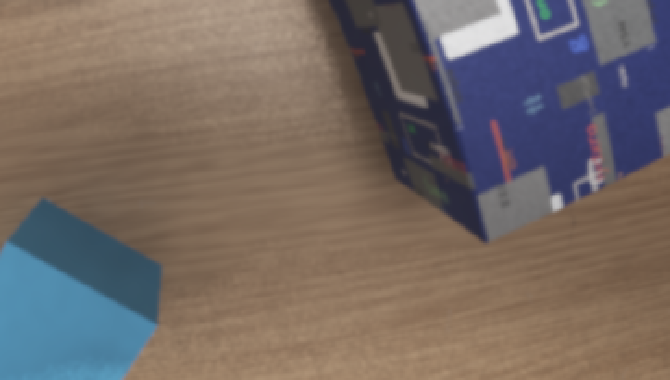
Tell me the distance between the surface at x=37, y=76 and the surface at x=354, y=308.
Approximately 13.8 centimeters
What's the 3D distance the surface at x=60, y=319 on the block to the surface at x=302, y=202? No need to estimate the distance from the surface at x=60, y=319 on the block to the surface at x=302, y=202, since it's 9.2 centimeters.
9.2 centimeters
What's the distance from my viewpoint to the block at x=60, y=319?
Approximately 15.6 centimeters
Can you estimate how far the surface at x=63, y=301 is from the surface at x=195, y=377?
Approximately 8.1 centimeters
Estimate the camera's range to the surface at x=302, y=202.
Approximately 21.5 centimeters
